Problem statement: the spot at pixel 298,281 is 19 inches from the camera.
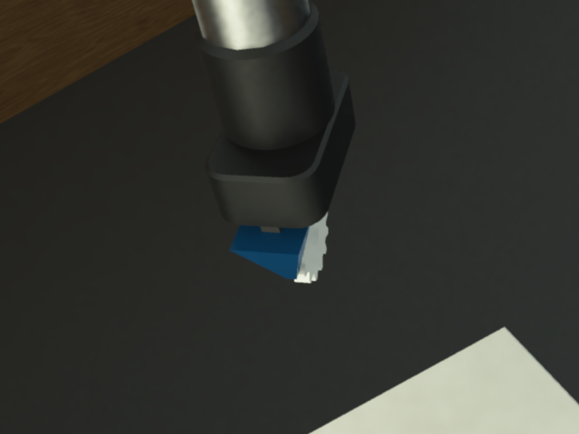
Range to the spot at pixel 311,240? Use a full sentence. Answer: Relative to the camera, the spot at pixel 311,240 sits at a depth of 18.9 inches.
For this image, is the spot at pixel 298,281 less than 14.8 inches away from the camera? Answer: No
